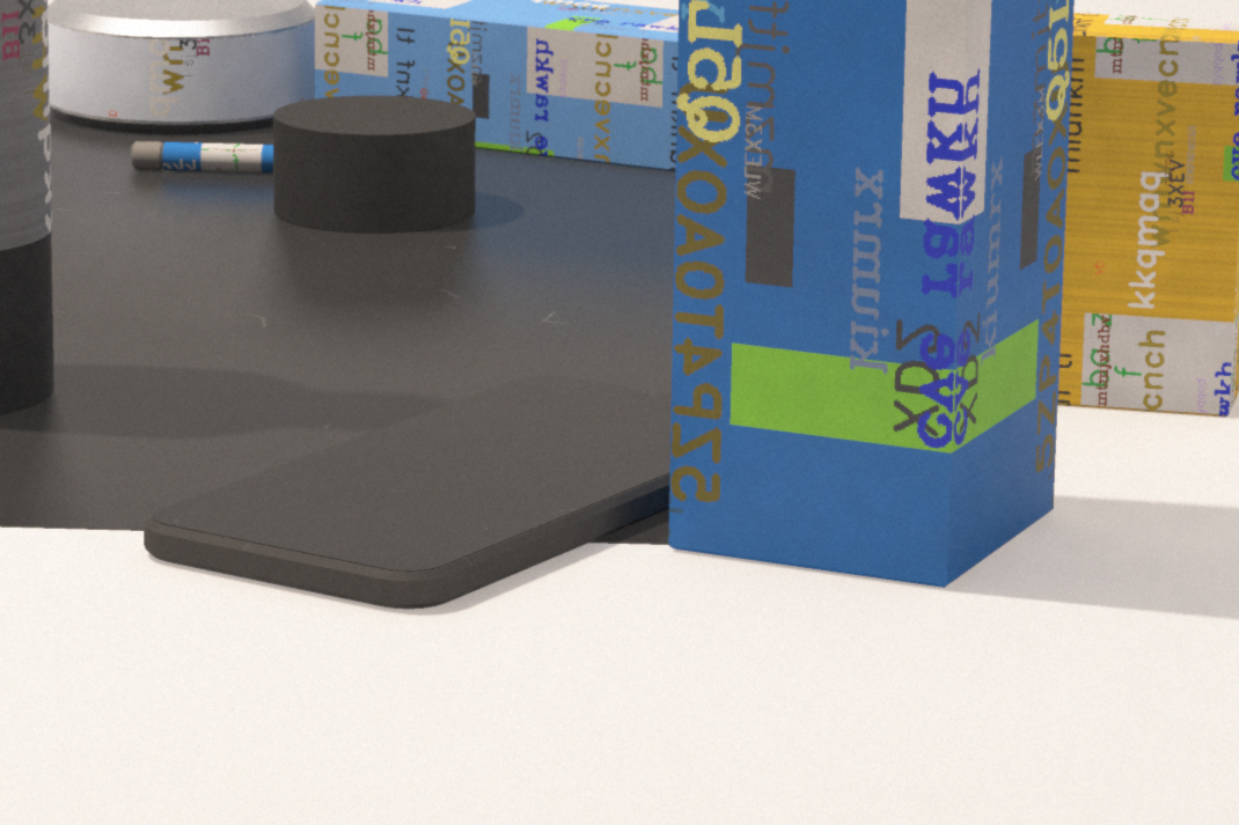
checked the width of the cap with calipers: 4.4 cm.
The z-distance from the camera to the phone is 81.3 cm.
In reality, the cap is 4.4 cm wide.
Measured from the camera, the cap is 103.4 cm away.
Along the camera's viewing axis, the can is 113.1 cm out.
